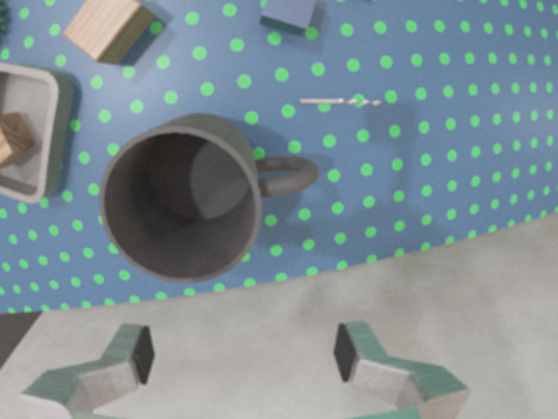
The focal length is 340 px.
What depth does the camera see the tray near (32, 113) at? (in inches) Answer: The camera is 8.3 inches from the tray near (32, 113).
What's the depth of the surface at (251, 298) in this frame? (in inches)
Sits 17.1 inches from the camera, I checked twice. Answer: That's given as 17.1 inches.
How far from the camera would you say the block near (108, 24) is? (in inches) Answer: The depth is 6.6 inches.
